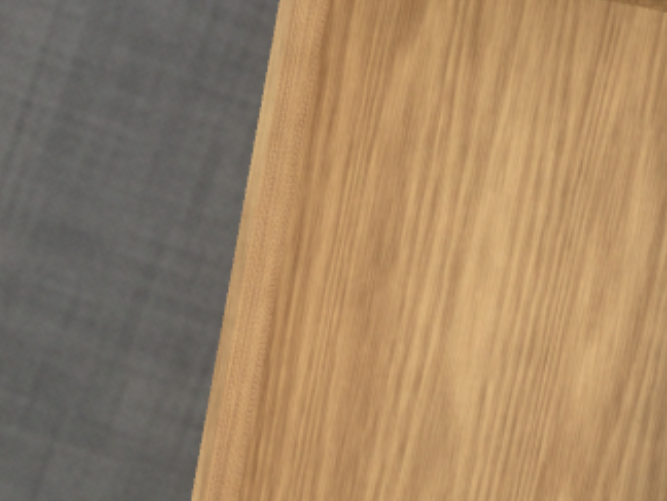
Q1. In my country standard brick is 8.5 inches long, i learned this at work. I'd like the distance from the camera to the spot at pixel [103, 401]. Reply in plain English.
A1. The distance between the lens and the spot at pixel [103, 401] is 11.5 inches.

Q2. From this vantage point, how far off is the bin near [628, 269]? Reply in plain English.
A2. The camera is separated from the bin near [628, 269] by 10.8 inches.

